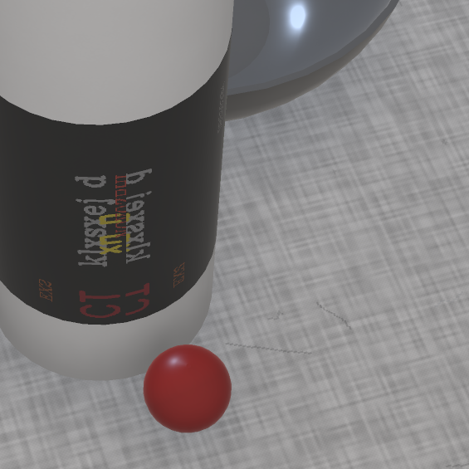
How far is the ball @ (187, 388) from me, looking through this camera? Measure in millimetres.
640 millimeters
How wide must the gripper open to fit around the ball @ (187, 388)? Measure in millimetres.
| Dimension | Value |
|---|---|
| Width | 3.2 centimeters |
32 millimeters
